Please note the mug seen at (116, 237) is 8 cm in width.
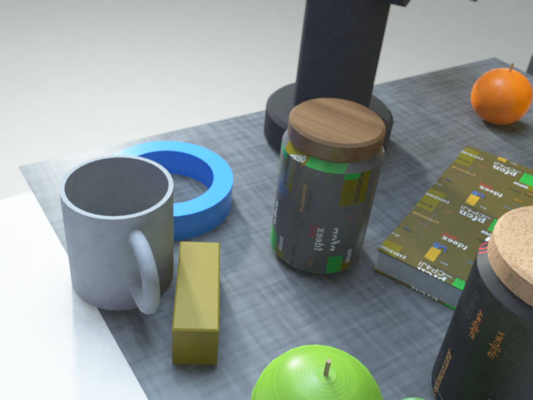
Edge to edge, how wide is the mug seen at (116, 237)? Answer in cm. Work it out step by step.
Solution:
True span ≈ 8.0 cm (as stated)
There's nothing to calculate: the width is 8.0 cm.
